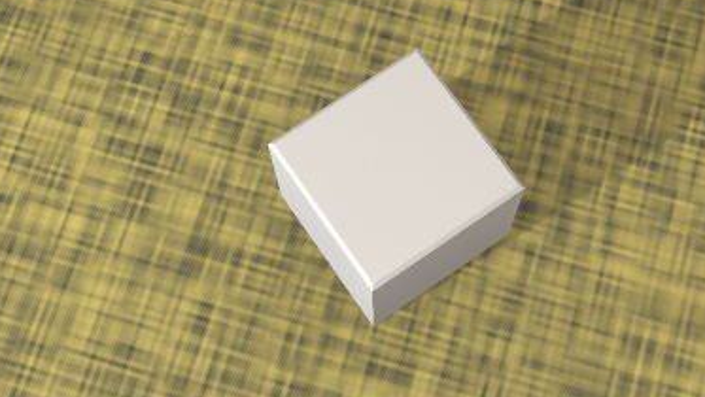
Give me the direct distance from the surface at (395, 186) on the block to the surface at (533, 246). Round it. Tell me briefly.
~0.05 meters

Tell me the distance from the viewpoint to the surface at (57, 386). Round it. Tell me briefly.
0.25 meters from the camera.

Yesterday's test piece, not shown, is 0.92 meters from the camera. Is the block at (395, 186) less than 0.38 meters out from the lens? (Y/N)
Y

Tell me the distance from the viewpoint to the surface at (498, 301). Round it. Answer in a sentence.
I'd say 0.25 meters.

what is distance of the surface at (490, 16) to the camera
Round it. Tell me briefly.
Maybe 0.27 meters.

